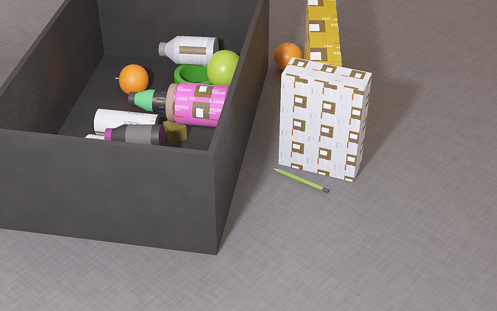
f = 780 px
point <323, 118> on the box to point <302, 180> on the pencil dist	0.4 feet
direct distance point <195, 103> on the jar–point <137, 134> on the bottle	0.5 feet
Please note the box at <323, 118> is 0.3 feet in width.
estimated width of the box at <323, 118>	0.3 feet
